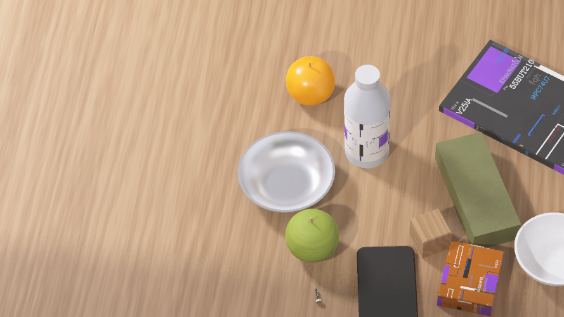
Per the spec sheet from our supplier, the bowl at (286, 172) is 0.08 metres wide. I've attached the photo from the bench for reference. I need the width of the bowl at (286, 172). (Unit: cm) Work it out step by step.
Physical size = 8.0 cm (your figure)
No estimate is needed, so the answer is 8.0 cm.
